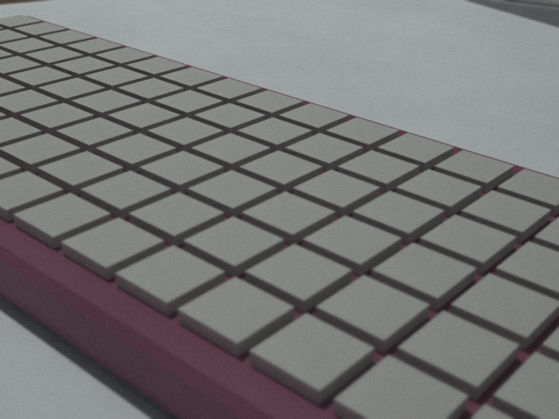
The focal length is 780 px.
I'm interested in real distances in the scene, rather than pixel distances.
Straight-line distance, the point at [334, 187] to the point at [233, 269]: 1.8 inches.
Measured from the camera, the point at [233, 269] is 6.5 inches away.
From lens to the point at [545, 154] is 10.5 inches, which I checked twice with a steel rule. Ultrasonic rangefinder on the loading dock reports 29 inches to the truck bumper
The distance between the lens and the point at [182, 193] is 7.9 inches.
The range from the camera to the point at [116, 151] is 8.5 inches.
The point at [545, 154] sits 10.5 inches from the camera.
